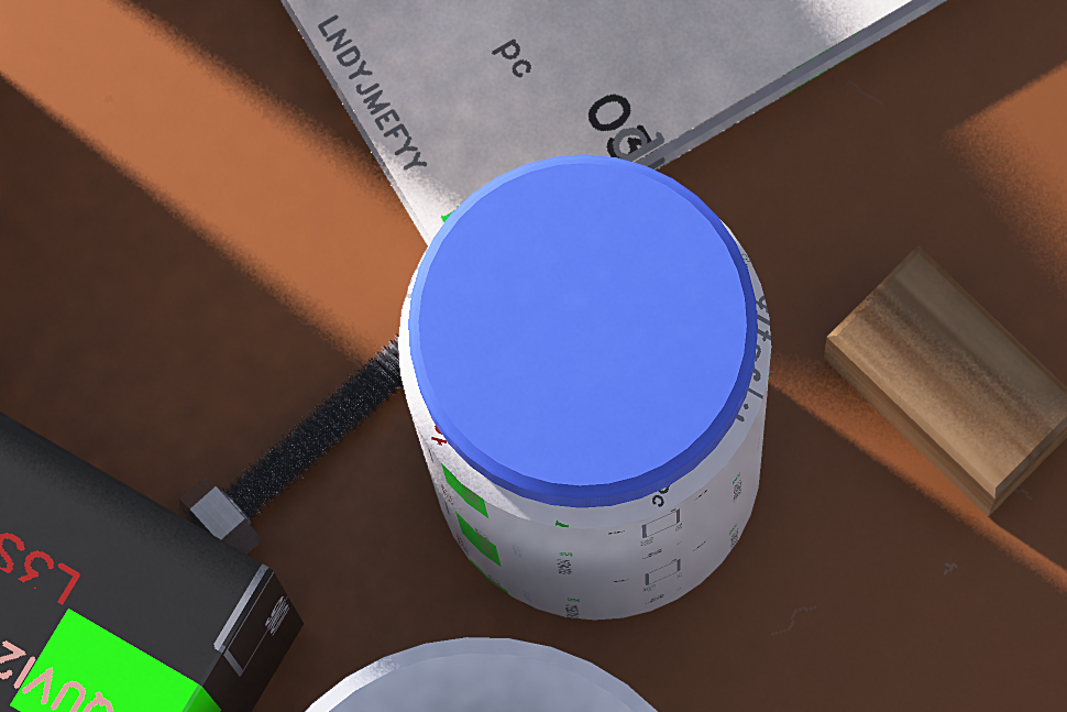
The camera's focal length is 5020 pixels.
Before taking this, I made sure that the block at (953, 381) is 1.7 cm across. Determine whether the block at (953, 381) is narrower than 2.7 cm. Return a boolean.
true
